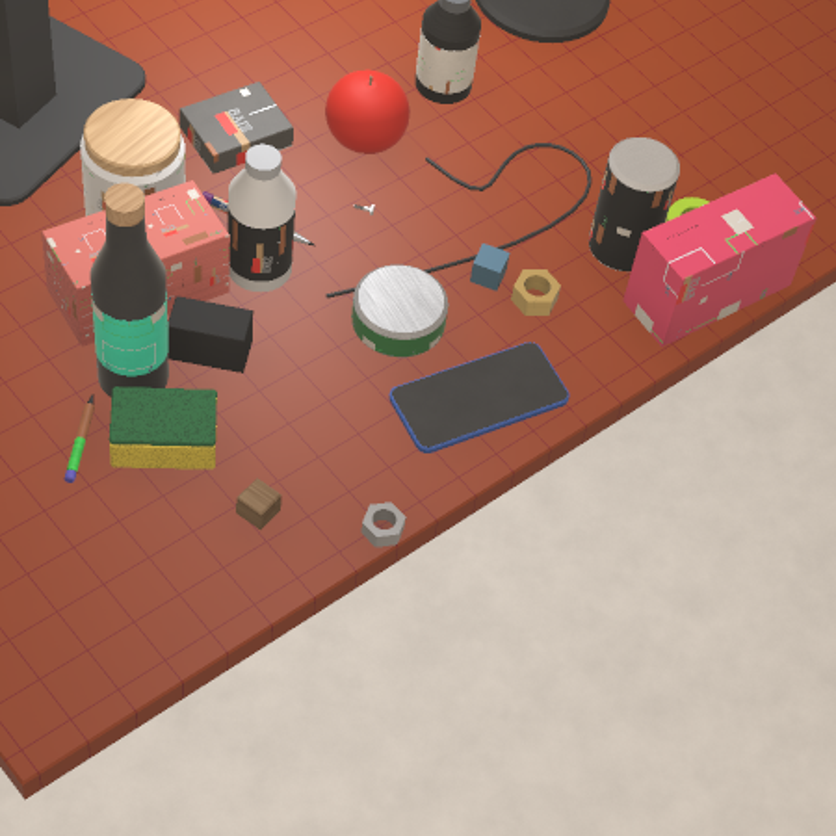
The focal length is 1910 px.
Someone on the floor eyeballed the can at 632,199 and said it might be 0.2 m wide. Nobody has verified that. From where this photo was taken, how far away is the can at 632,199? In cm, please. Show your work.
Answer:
Actual span ≈ 6.5 cm
Edges: (599, 195), (667, 213)
Span in the image = √((667 − 599)² + (213 − 195)²) = 70 px
Depth = focal length × actual span / span in the image = 1910 × 6.5 / 70 = 177.4 cm
